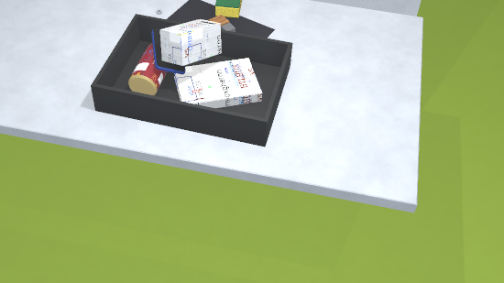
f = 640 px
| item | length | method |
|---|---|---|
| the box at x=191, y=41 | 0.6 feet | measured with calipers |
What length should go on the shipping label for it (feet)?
According to the information above, 0.6 feet.
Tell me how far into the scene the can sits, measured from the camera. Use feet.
The camera is 6.2 feet from the can.
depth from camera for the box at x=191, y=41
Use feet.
That's 6 feet.
